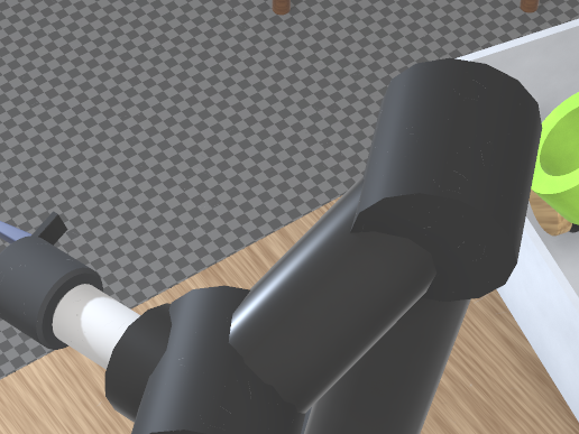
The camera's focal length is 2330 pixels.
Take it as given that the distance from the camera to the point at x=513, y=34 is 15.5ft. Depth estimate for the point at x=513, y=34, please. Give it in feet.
15.5ft
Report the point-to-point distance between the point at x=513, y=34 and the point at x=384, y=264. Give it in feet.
9.3ft
